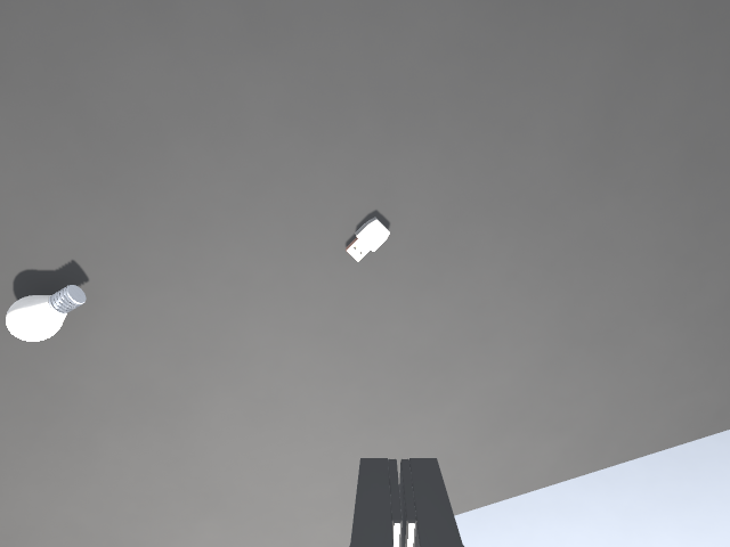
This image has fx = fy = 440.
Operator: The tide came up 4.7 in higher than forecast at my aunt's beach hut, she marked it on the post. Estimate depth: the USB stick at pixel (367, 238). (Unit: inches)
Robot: That's 11.3 in.
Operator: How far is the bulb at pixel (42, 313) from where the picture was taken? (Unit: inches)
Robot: Close to 10.2 in.
